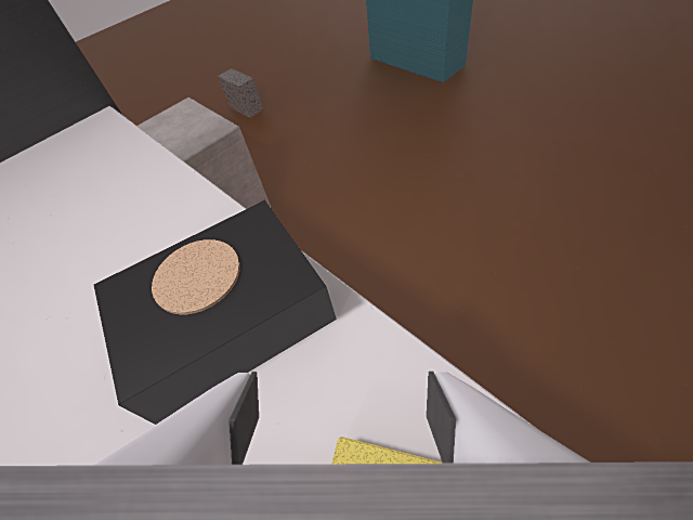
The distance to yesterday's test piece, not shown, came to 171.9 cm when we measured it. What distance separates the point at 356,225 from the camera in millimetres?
1747 mm.

